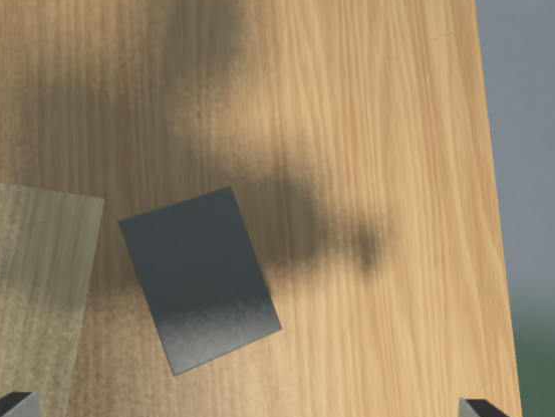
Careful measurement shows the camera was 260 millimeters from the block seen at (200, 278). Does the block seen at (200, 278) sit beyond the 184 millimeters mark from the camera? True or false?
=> true
